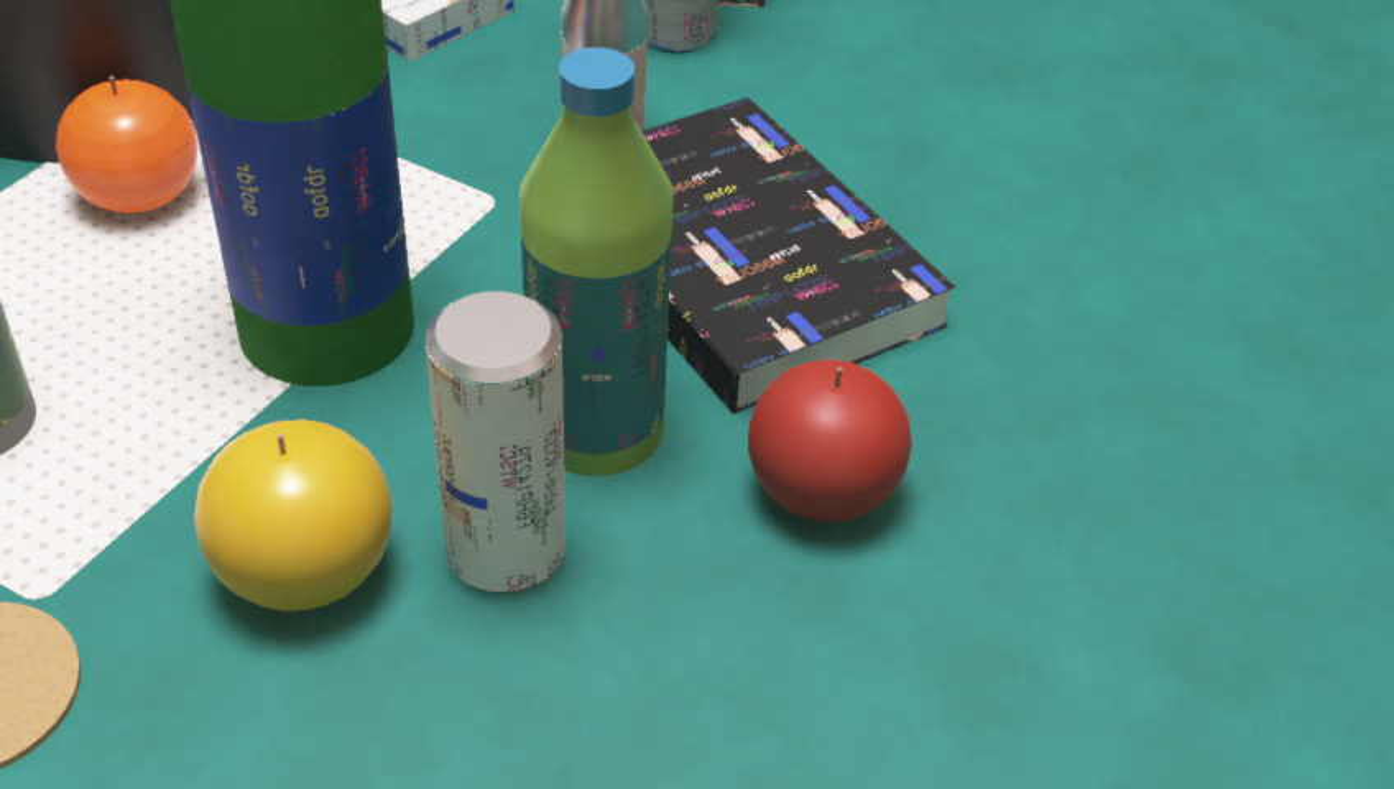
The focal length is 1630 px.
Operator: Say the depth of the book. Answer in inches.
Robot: approximately 33.2 in
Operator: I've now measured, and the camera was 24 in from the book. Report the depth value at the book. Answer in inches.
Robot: 24 in
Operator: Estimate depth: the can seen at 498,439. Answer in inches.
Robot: approximately 18.2 in
